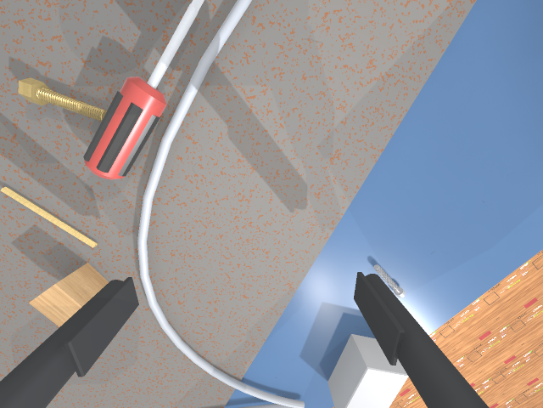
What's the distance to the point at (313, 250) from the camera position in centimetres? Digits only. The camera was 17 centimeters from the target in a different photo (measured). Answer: 12.9
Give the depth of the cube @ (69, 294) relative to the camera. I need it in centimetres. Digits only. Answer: 10.9
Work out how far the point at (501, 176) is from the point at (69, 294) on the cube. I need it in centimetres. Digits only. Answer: 25.9
